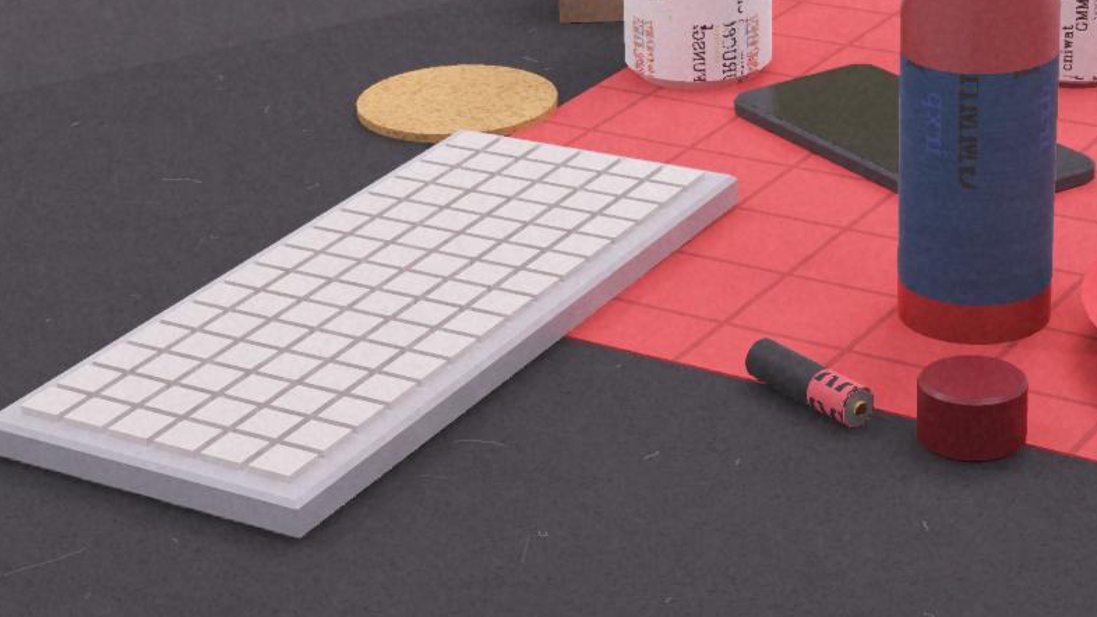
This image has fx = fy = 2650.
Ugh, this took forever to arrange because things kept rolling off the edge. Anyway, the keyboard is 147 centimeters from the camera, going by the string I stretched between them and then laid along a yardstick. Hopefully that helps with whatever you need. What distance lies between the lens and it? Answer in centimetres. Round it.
147 centimeters.
